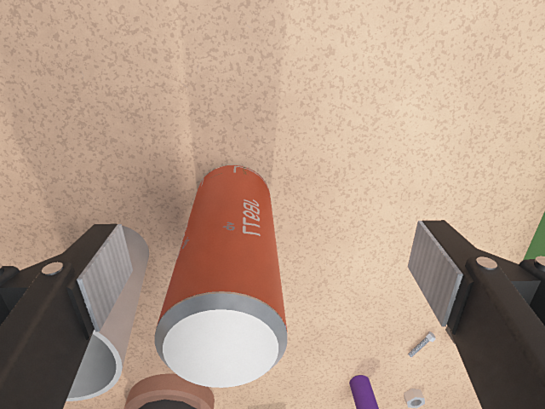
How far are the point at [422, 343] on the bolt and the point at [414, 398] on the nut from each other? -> 8.1 cm
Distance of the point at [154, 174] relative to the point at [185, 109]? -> 5.2 cm
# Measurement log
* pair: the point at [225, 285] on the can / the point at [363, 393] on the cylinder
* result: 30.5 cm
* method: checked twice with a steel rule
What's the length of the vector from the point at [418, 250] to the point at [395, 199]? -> 17 cm
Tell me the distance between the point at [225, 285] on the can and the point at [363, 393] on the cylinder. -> 30.5 cm
